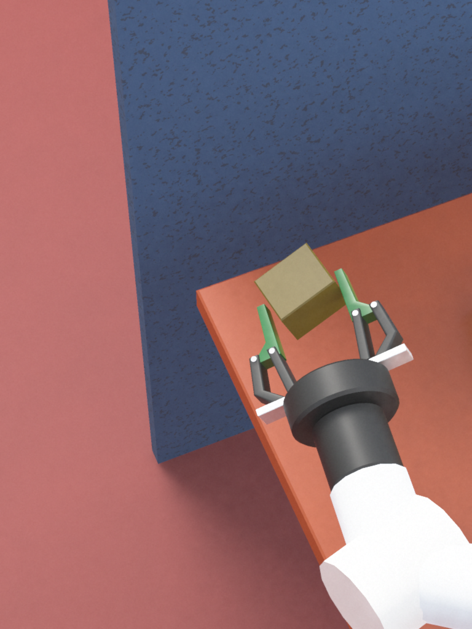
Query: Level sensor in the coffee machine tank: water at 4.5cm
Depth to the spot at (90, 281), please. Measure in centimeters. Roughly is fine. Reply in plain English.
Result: Measured from the camera, the spot at (90, 281) is 224cm away.
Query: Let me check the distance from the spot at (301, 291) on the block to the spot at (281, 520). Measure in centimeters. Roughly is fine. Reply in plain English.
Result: Straight-line distance, the spot at (301, 291) on the block to the spot at (281, 520): 83cm.
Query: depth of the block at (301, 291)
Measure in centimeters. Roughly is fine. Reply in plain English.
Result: The block at (301, 291) has a depth from the camera of 128cm.
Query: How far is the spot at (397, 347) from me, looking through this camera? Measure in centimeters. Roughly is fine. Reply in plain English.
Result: Seen from the camera, the spot at (397, 347) lies at a depth of 124cm.
